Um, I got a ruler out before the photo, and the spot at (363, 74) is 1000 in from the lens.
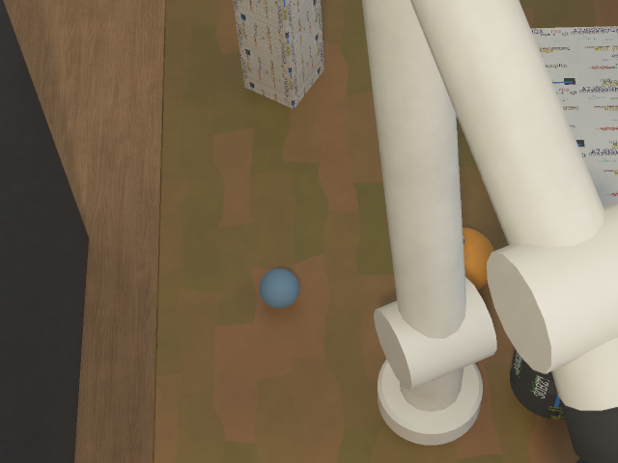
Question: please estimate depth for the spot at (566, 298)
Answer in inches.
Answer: About 27.9 in.

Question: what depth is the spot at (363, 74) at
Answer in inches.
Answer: Roughly 58.7 in. The 1000 in figure must have the wrong number or unit.

